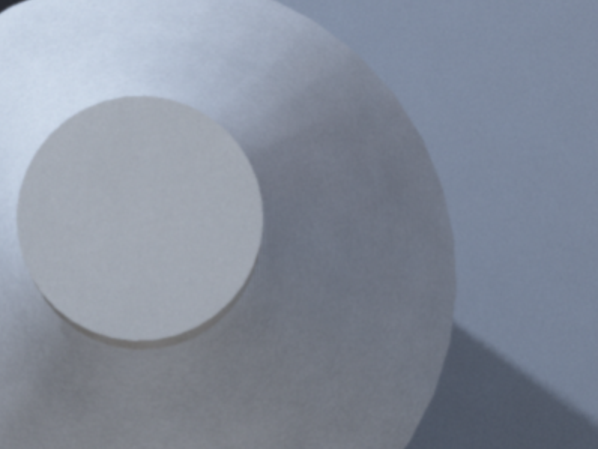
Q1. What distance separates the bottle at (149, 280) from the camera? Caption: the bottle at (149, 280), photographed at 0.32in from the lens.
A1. That 0.32in doesn't fit this picture. I'd estimate 17in.

